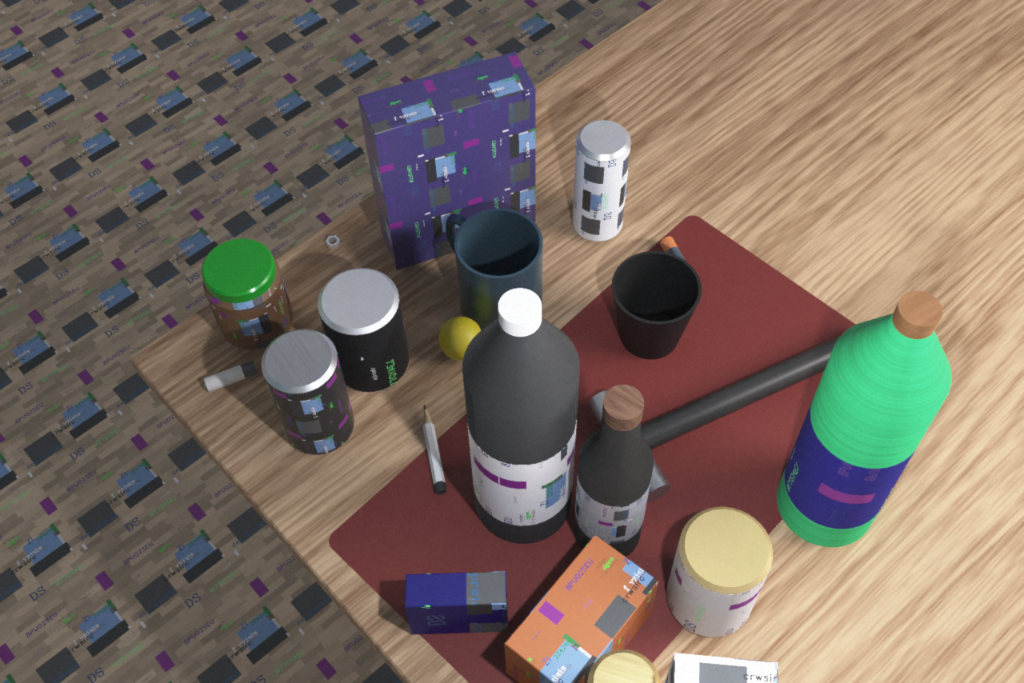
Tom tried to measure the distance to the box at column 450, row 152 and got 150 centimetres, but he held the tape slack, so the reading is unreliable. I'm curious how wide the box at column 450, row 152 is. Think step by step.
Depth ≈ 111.8 cm
Endpoints: (373, 184), (535, 138)
Size in pixels = √((535 - 373)² + (184 - 138)²) = 168 px
Focal length ≈ 1170 px
True size = depth · size in pixels / focal length = 111.8 · 168 / 1170 = 16.1 cm
